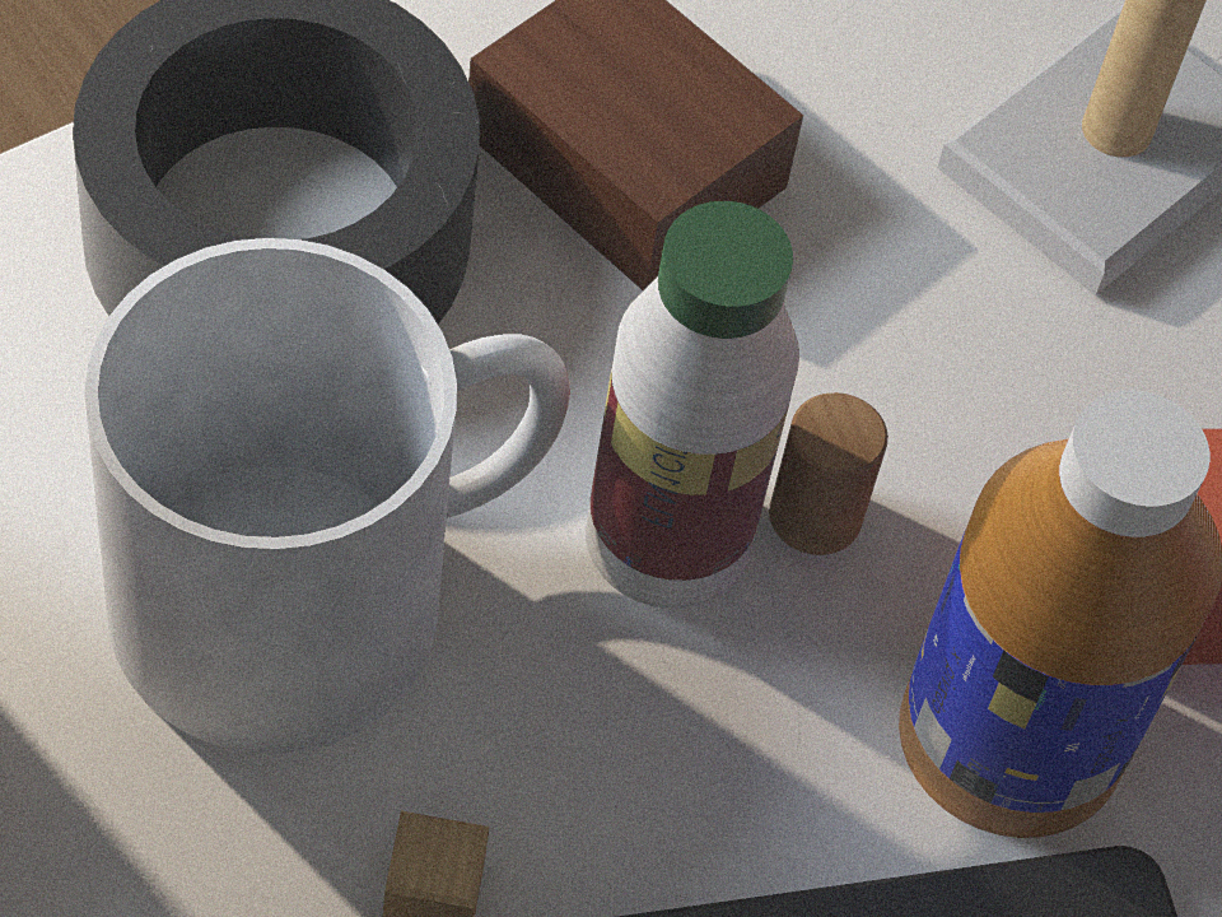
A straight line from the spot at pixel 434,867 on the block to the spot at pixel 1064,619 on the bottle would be 16 centimeters long.
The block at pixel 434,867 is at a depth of 72 centimeters.
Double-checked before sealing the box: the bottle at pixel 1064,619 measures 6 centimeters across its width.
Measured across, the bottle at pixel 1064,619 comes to 6 centimeters.
